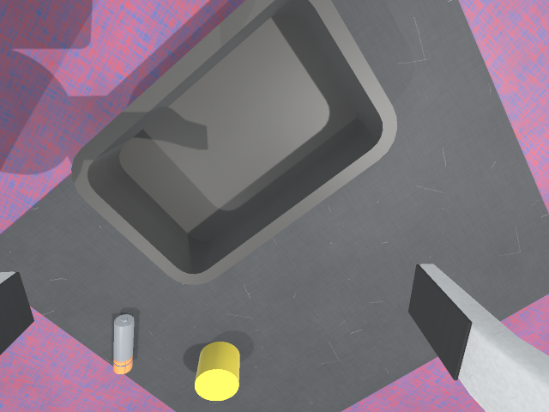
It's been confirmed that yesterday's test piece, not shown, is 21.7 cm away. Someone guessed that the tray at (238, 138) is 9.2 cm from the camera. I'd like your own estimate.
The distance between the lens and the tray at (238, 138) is 20.5 cm.
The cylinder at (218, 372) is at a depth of 24.5 cm.
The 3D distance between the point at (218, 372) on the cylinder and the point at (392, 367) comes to 16.6 cm.
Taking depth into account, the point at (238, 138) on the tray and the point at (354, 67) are 8.4 cm apart.
